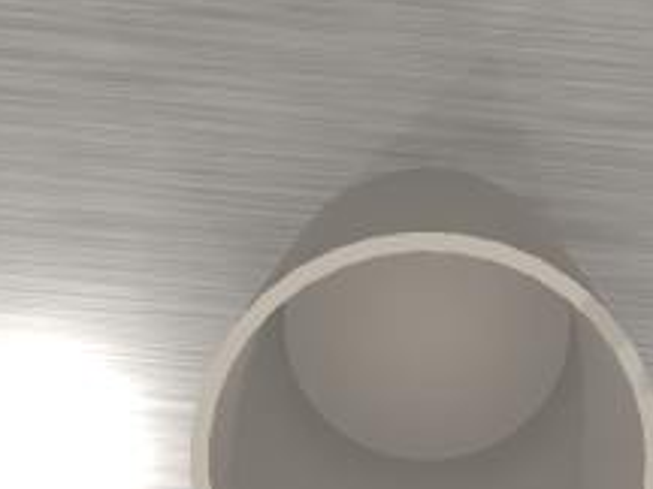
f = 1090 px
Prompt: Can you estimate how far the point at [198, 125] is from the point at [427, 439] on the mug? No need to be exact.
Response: 10 cm

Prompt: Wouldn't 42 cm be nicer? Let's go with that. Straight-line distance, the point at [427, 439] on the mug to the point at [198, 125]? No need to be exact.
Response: 10 cm

